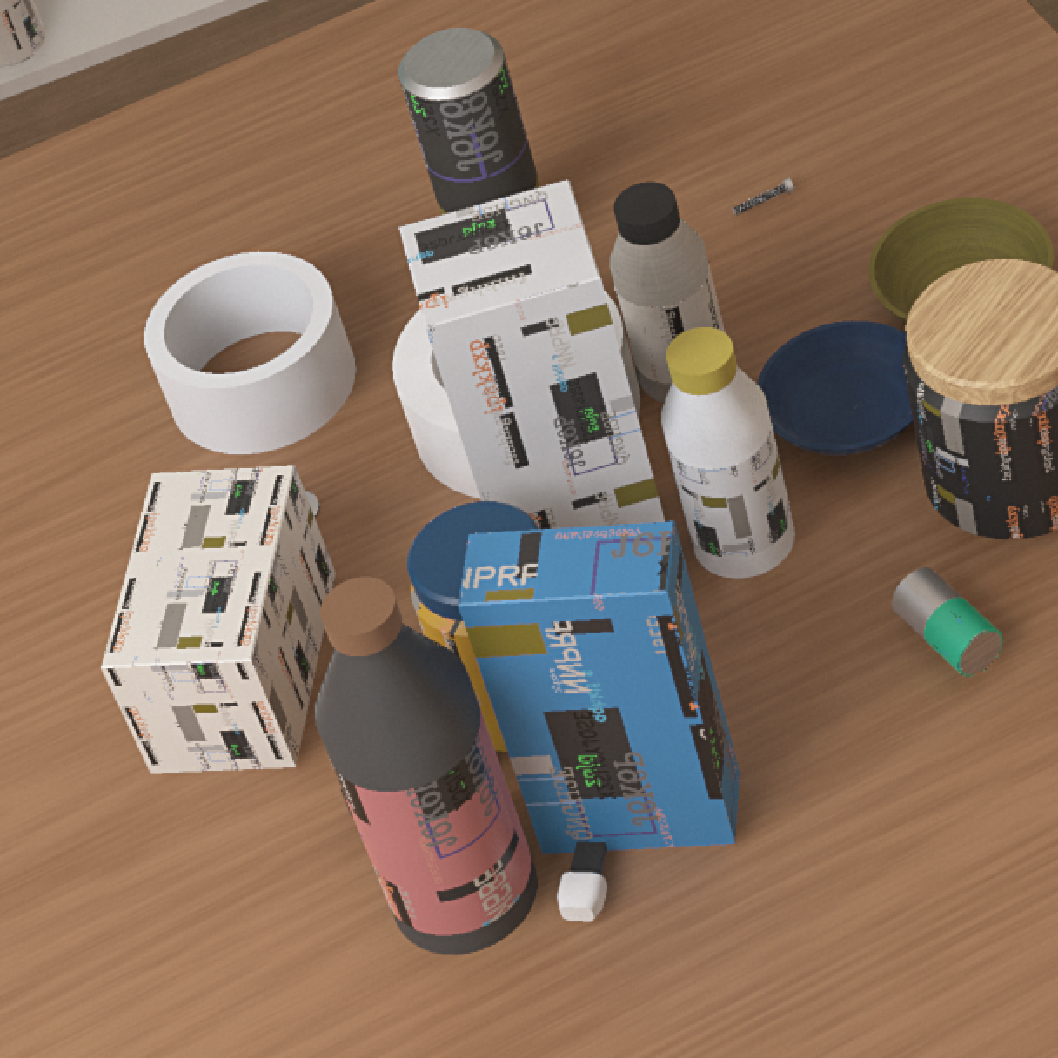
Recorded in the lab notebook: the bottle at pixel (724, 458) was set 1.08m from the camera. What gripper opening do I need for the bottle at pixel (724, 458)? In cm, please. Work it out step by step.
Distance from the camera ≈ 108.0 cm (as stated)
Edges: (672, 465), (773, 440)
Apparent span = sqrt((773 - 672)^2 + (465 - 440)^2) = 104 px
Focal length ≈ 3310 px
Actual span = distance from the camera * apparent span / focal length = 108.0 * 104 / 3310 = 3.4 cm
